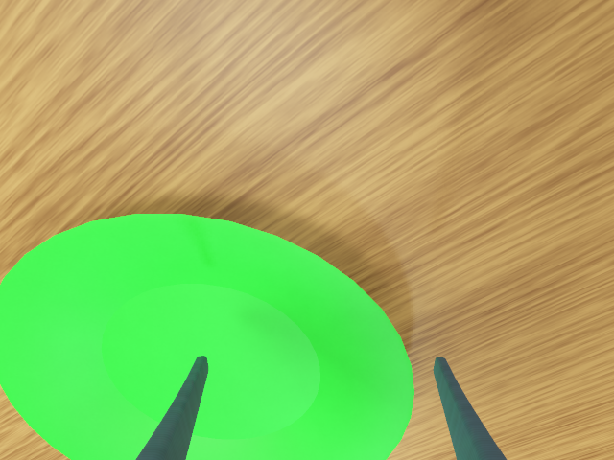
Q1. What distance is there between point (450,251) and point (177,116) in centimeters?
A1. 10.3

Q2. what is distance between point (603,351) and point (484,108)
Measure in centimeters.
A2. 11.6

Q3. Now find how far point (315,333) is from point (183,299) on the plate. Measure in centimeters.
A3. 5.3

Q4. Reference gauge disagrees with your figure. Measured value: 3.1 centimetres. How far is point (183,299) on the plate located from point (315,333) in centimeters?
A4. 3.1

